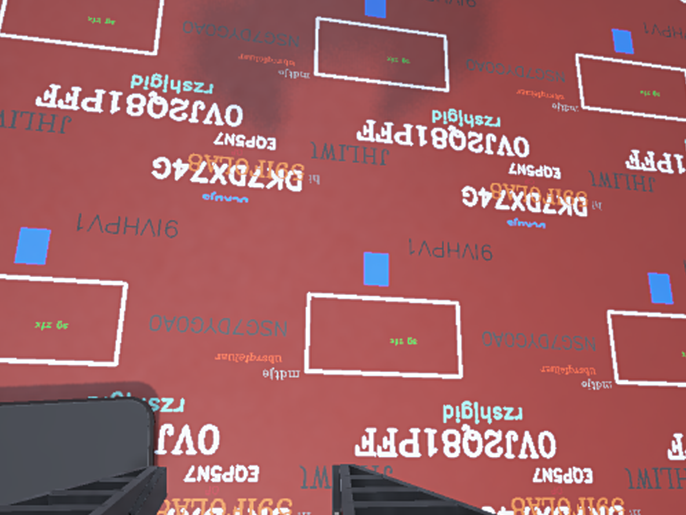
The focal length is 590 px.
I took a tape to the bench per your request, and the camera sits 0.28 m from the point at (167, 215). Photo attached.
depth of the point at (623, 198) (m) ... 0.333
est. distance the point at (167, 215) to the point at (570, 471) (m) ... 0.227
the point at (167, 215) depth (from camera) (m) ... 0.28
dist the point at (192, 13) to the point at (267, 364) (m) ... 0.19
